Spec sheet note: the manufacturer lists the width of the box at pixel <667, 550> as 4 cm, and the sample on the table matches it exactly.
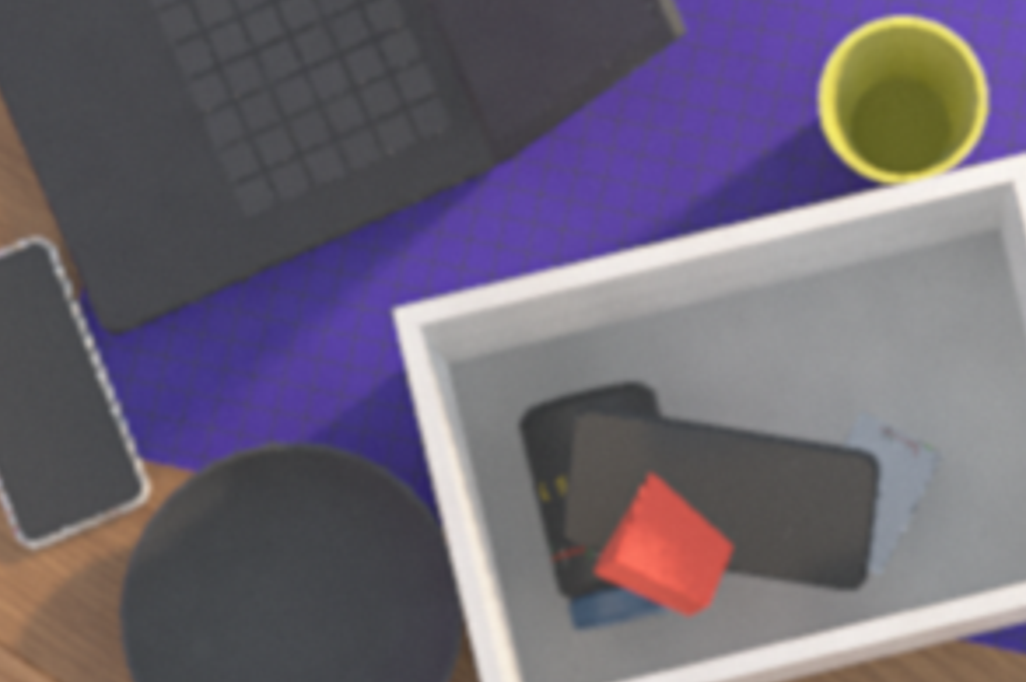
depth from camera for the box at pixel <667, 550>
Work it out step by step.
Actual size ≈ 4.0 cm (given)
Edges: (620, 522), (720, 572)
Size in the image = √((720 - 620)² + (572 - 522)²) = 112 px
Focal length ≈ 6140 px
Depth = focal length × actual size / size in the image = 6140 × 4.0 / 112 = 219.3 cm
